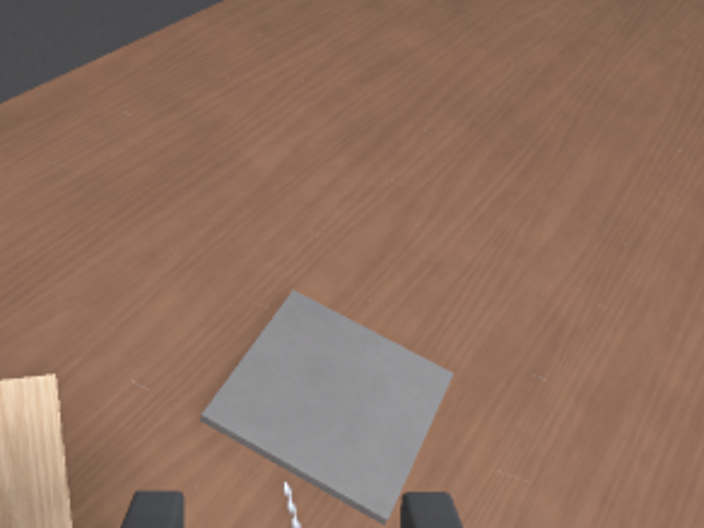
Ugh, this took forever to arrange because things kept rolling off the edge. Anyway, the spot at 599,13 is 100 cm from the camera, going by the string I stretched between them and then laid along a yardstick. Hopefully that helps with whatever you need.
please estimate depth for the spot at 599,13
100 cm.
